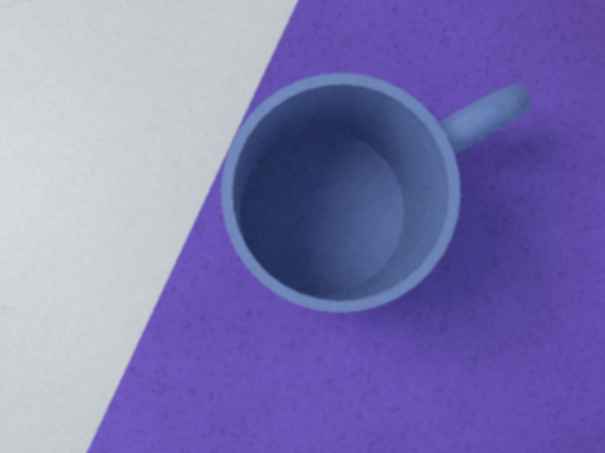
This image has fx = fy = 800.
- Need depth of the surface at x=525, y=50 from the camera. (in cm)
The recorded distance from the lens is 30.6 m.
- I think there's been a mix-up: it looks like 30.6 centimetres, not 30.6 m.
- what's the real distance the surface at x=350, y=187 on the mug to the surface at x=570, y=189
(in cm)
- About 8.2 centimetres
